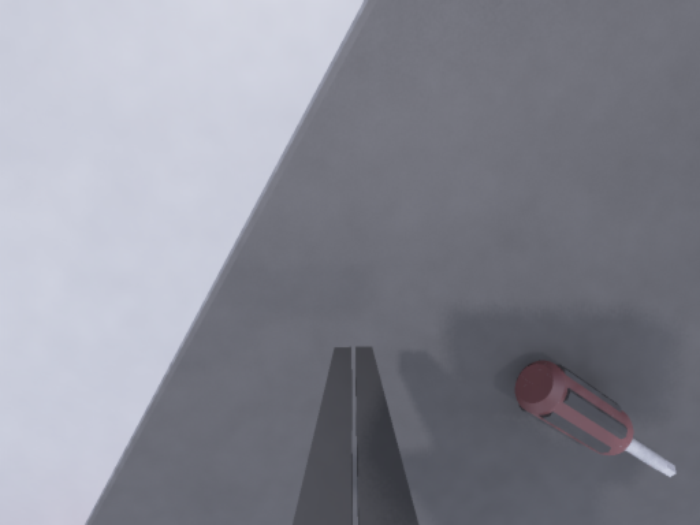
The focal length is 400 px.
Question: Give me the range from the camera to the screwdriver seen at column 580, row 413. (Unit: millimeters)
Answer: I'd estimate 164 mm.

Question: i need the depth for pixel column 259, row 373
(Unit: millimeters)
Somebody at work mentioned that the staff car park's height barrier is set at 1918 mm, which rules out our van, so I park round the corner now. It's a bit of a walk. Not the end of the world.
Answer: The depth is 173 mm.

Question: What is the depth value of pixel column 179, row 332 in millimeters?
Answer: Pixel column 179, row 332 sits about 1150 mm away.

